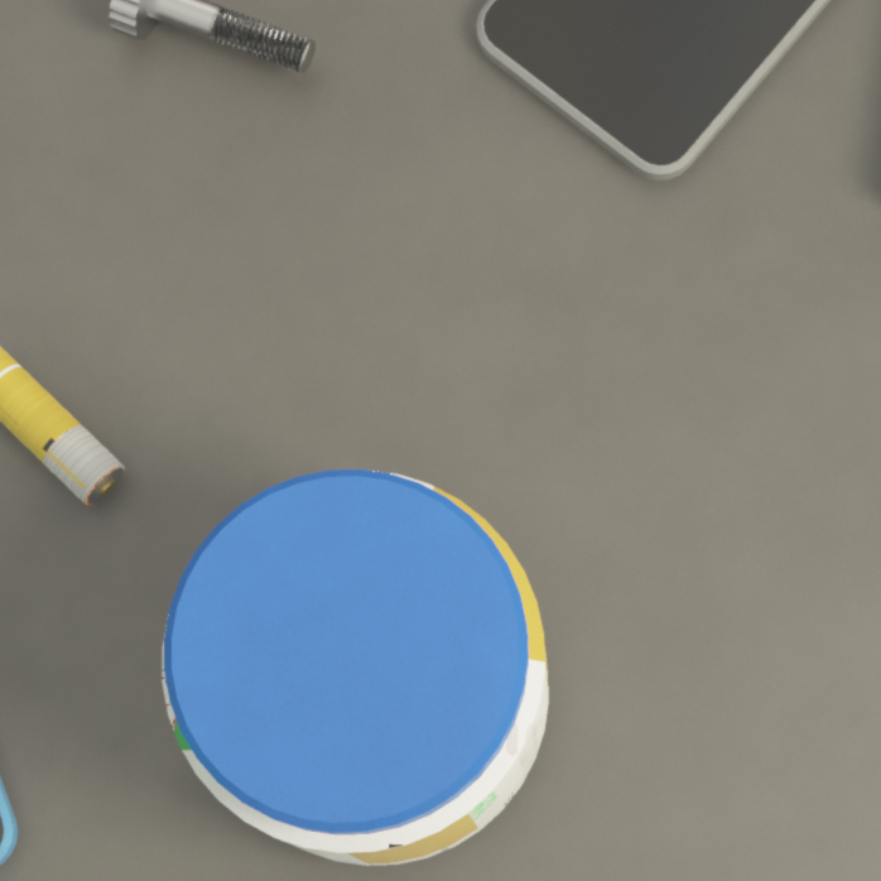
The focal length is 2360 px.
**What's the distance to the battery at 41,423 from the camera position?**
Relative to the camera, the battery at 41,423 sits at a depth of 62.5 cm.

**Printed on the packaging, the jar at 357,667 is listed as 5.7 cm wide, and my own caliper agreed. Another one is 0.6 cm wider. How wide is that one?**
That would be 6.3 cm.

